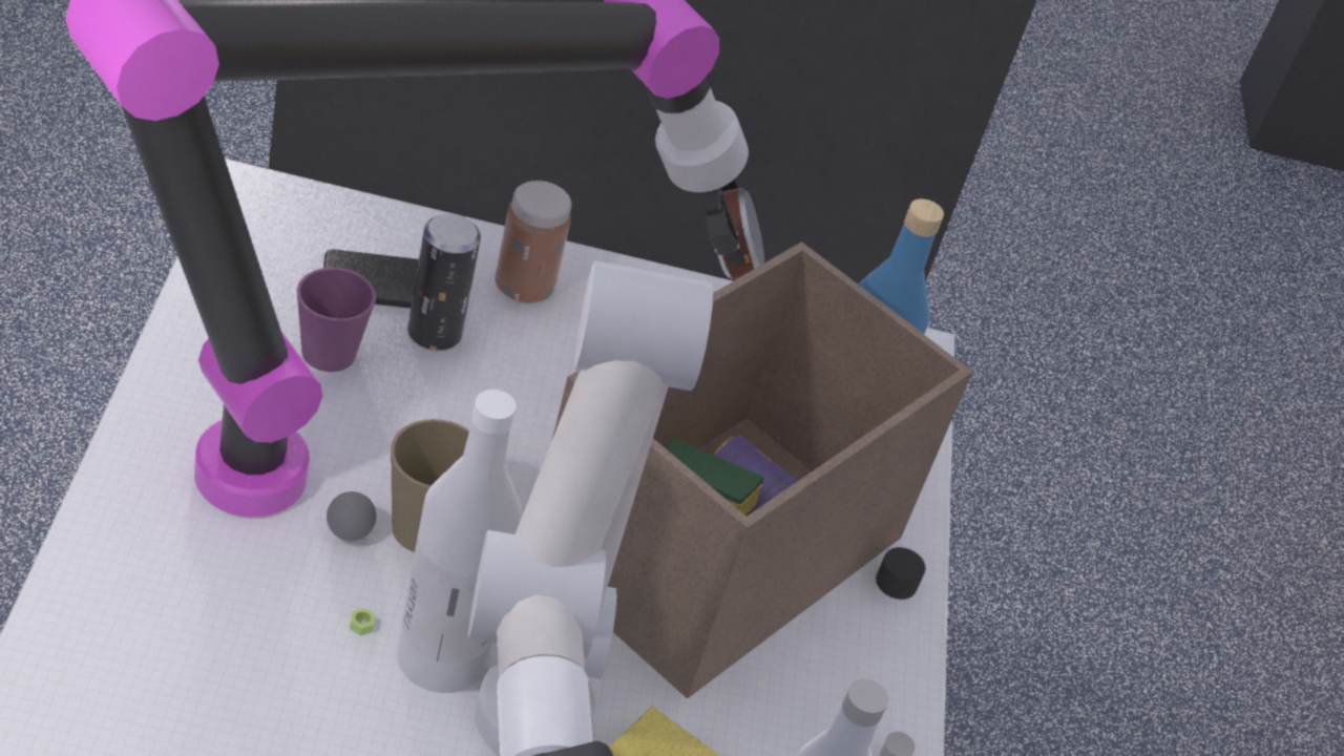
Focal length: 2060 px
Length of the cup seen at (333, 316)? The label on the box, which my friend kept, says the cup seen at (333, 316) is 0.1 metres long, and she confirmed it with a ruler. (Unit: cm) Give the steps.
True span ≈ 10.0 cm (from the question)
There's nothing to calculate: the length is 10.0 cm.
